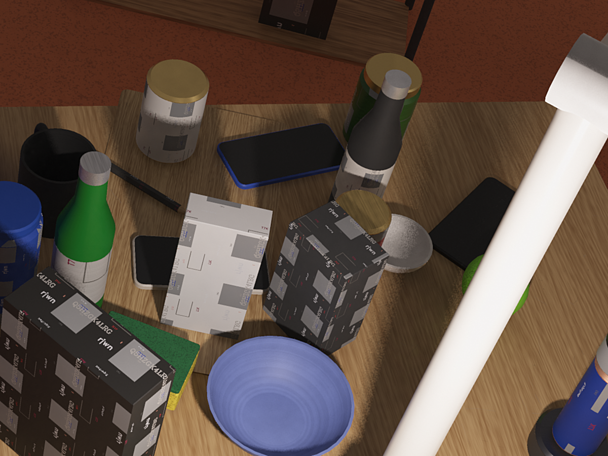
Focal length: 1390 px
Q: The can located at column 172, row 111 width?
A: 0.07 meters
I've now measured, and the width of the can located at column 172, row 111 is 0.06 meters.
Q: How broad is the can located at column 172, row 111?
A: 0.06 meters
